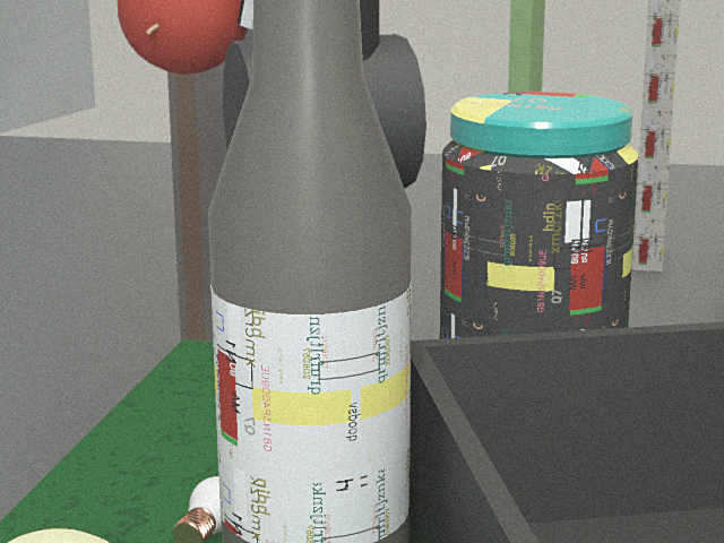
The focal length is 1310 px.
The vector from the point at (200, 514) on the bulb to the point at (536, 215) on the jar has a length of 0.181 metres.
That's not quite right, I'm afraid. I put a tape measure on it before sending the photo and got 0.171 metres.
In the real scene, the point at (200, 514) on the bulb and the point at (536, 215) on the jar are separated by 0.171 metres, point to point.
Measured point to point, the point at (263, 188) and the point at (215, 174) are 1.766 metres apart.
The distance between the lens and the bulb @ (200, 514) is 0.438 metres.
